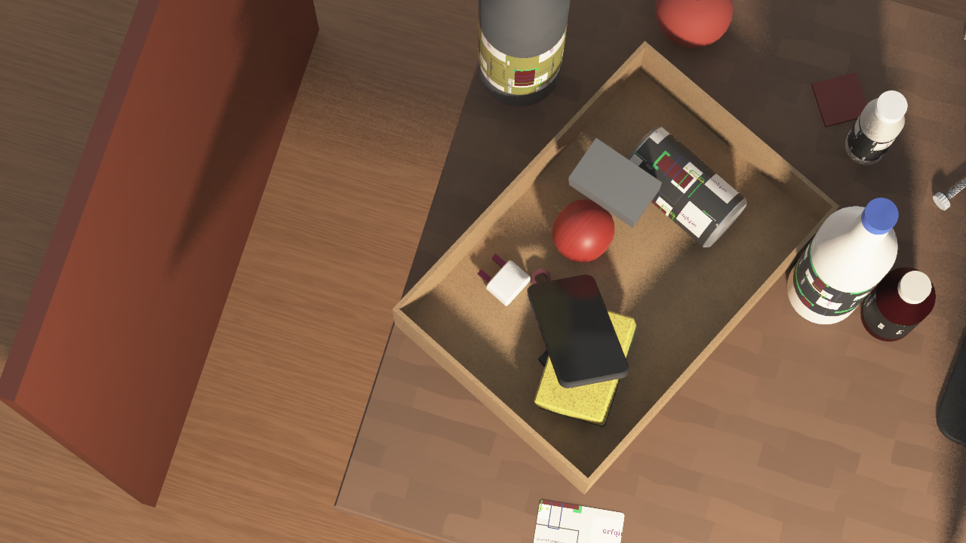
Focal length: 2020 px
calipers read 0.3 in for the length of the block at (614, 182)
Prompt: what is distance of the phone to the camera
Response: It's about 6.5 feet away.

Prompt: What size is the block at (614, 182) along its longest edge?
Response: It looks closer to 0.3 feet, so I'd double-check that 0.3 in.

